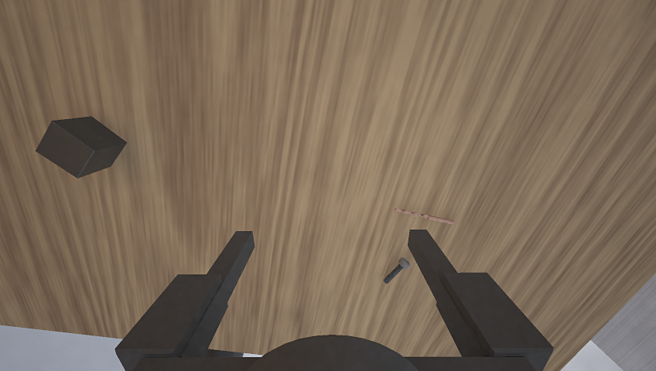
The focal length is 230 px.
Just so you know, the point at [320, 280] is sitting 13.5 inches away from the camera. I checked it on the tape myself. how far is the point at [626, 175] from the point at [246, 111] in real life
18.4 inches
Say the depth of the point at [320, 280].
13.5 inches
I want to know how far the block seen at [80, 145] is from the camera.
8.7 inches
